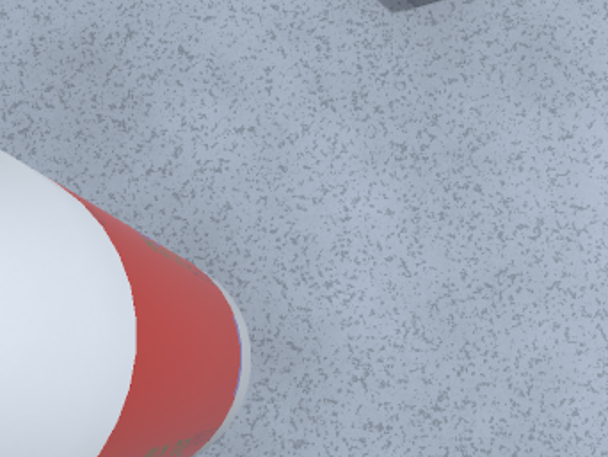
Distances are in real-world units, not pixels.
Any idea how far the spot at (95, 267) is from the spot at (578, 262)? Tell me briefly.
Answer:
roughly 15.6 centimetres
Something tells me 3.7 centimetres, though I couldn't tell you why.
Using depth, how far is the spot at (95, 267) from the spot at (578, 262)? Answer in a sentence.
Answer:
I'd say 15.6 centimetres.
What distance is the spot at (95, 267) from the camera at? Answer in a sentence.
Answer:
I'd say 11.9 centimetres.
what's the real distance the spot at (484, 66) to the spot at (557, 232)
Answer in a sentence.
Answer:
It comes to 5.4 centimetres.
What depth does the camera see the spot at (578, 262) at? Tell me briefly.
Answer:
23.2 centimetres or so.
